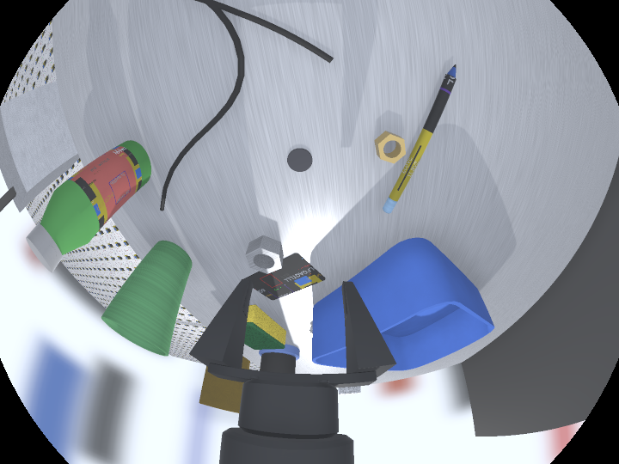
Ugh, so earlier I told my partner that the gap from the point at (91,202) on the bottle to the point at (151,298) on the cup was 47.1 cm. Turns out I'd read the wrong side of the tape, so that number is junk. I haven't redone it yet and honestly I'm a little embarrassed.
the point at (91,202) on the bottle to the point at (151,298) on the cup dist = 10.2 cm.
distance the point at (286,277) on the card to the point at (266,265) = 4 cm.
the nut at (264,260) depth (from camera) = 20.4 cm.
